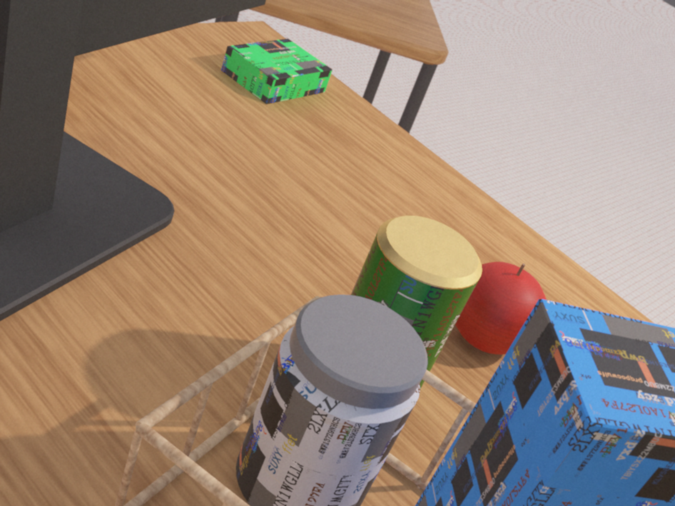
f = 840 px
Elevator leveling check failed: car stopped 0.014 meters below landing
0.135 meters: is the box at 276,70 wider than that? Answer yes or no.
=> No
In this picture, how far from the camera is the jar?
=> Approx. 0.395 meters
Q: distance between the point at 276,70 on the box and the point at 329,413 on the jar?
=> Approx. 0.517 meters
